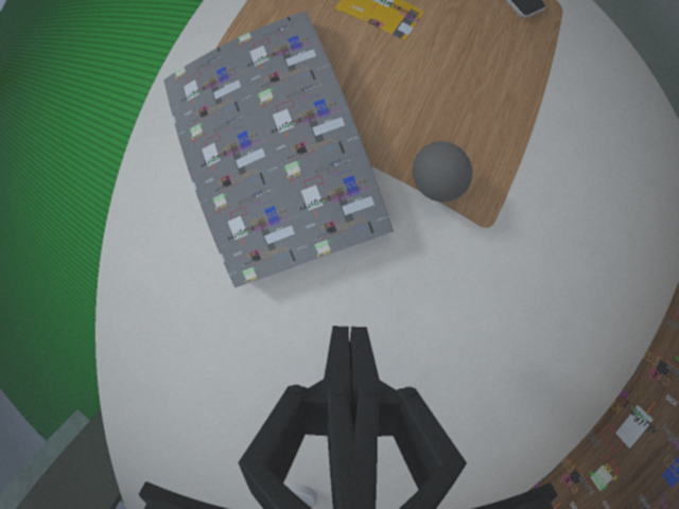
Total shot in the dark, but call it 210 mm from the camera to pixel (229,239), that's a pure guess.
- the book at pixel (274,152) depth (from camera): 236 mm
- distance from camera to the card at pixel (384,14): 221 mm
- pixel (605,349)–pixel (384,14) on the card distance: 623 mm
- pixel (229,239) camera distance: 255 mm
